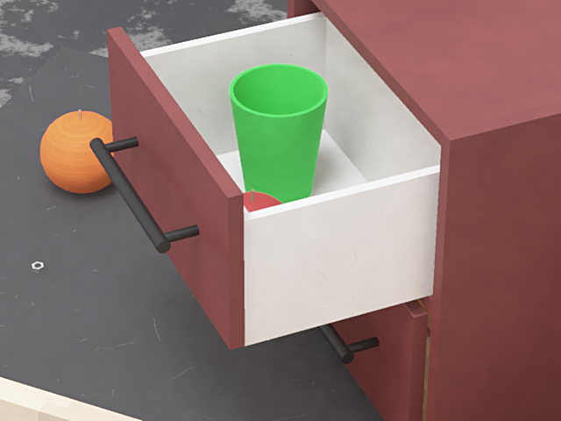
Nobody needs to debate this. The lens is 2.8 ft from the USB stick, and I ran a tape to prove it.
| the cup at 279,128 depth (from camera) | 5.4 ft |
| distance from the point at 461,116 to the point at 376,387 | 0.9 ft |
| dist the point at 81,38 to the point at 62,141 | 5.6 ft |
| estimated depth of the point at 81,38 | 12 ft |
